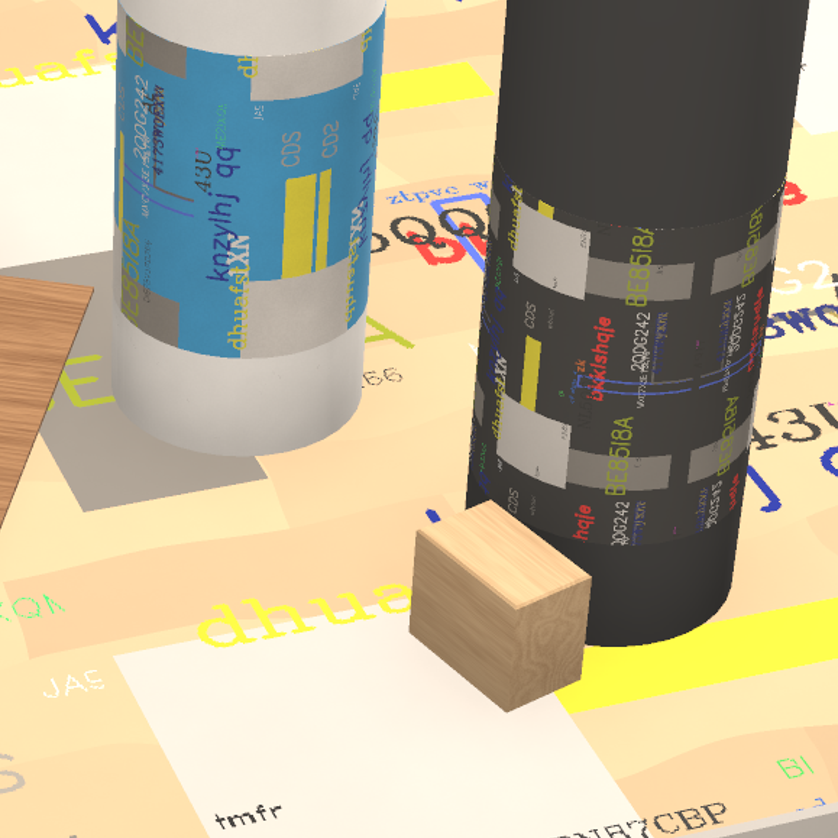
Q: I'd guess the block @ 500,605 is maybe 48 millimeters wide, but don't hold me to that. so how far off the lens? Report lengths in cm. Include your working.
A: Actual size ≈ 6.6 cm
Edges: (415, 535), (580, 671)
Apparent size = √((580 - 415)² + (671 - 535)²) = 214 px
Focal length ≈ 3600 px
Depth = focal length · actual size / apparent size = 3600 · 6.6 / 214 = 111.0 cm
